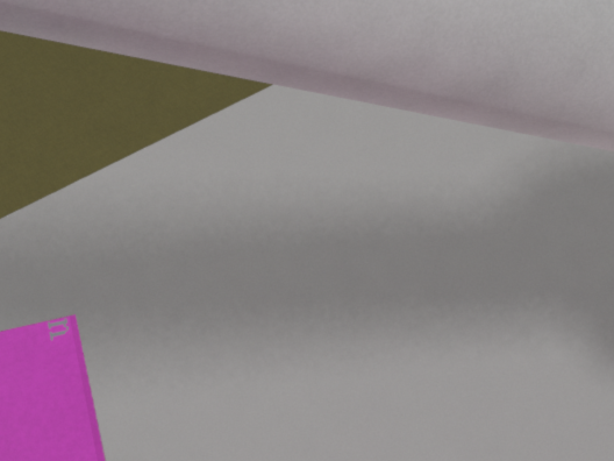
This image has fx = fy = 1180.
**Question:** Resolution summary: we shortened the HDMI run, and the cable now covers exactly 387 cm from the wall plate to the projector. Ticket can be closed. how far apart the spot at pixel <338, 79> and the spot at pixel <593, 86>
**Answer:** approx. 5.9 cm

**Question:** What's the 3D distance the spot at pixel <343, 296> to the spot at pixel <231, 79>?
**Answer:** approx. 133.4 cm

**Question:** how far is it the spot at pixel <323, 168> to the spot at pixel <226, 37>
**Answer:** approx. 39.1 cm

